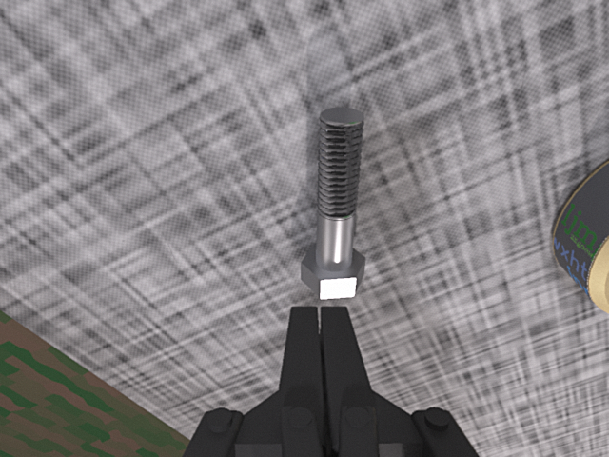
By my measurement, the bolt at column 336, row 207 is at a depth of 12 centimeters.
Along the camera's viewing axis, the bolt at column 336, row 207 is 12 centimeters out.
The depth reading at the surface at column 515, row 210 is 14.7 centimeters.
